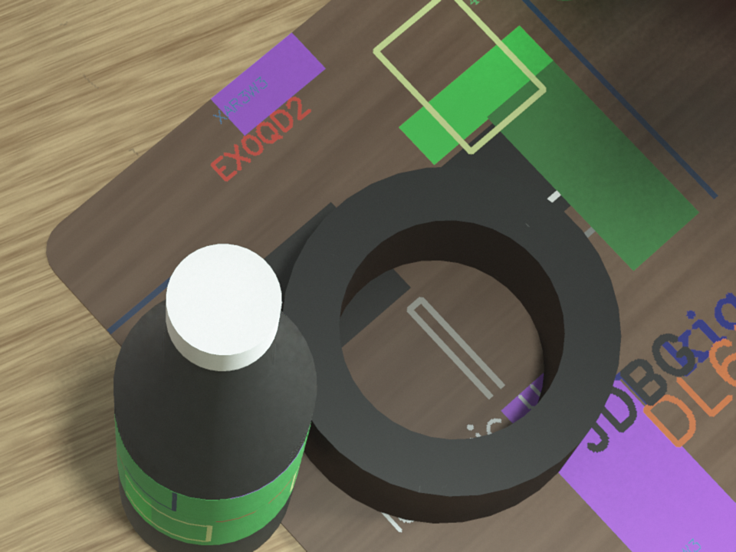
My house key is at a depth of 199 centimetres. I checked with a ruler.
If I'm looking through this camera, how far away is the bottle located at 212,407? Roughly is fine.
72 centimetres.
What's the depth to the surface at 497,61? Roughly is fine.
95 centimetres.
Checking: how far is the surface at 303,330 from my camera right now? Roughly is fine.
86 centimetres.
